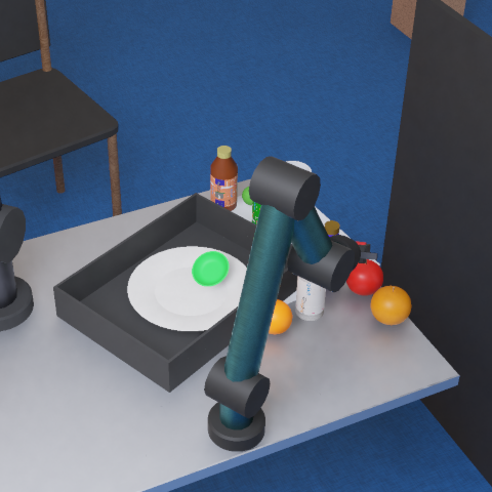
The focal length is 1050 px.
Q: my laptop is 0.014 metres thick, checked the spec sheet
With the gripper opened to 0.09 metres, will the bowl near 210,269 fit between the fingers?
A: yes
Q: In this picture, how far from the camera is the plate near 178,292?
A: 2.06 metres
